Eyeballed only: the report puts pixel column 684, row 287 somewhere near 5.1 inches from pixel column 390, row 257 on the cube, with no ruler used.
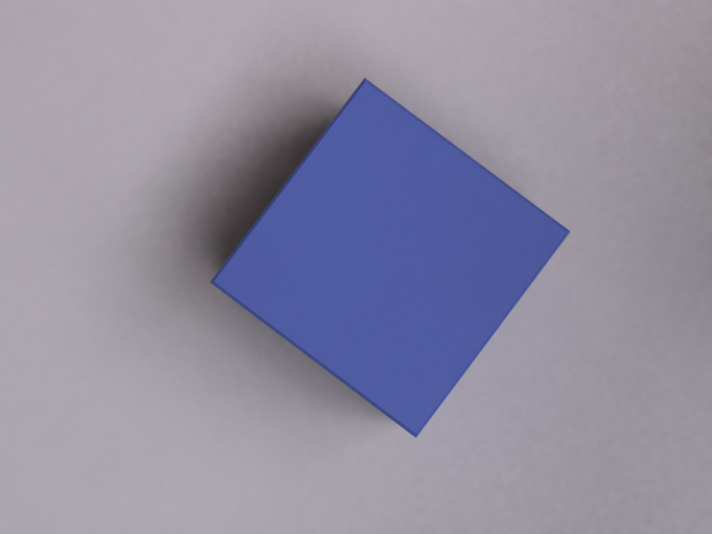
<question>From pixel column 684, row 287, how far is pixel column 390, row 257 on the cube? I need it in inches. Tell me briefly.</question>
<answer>roughly 3.8 inches</answer>
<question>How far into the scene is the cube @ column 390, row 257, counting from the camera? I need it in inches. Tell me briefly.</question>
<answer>Depth: 13 inches.</answer>
